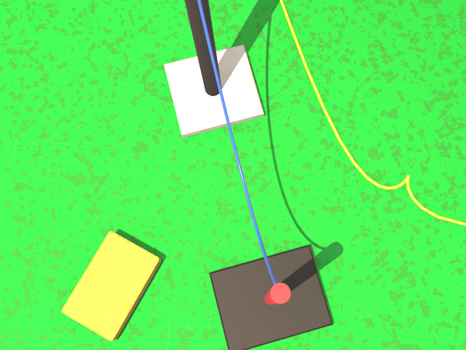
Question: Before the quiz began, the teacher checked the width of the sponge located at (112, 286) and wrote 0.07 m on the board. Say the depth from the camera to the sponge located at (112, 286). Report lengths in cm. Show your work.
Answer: Physical size ≈ 7.0 cm, as given
Edges: (85, 270), (138, 301)
Size in the image = √((138 − 85)² + (301 − 270)²) = 61 px
Focal length ≈ 570 px
Distance = focal length × physical size / size in the image = 570 × 7.0 / 61 = 65.4 cm
